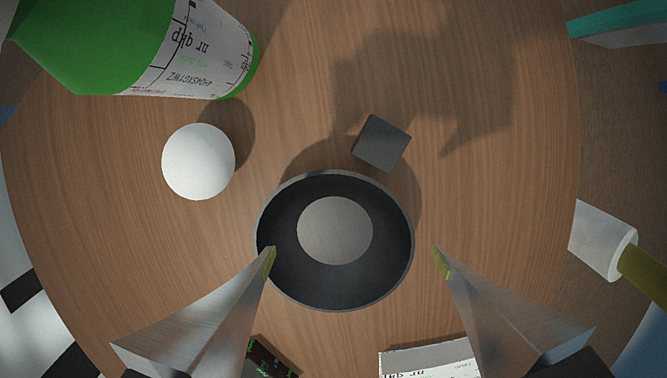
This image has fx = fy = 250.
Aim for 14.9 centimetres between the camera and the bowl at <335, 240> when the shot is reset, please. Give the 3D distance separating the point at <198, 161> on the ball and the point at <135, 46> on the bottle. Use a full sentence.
In the real scene, the point at <198, 161> on the ball and the point at <135, 46> on the bottle are separated by 9.1 centimetres, point to point.
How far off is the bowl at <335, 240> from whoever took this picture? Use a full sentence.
The distance from the camera to the bowl at <335, 240> is 20.5 centimetres.
